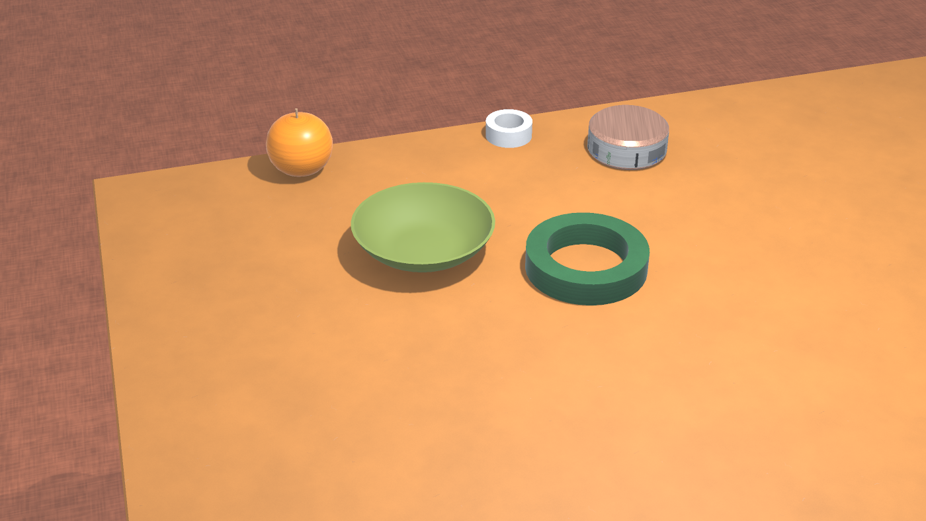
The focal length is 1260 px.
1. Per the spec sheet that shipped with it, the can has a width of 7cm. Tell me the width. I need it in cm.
7cm
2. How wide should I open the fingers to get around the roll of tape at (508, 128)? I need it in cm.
approx. 4cm
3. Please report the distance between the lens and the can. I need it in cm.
approx. 111cm
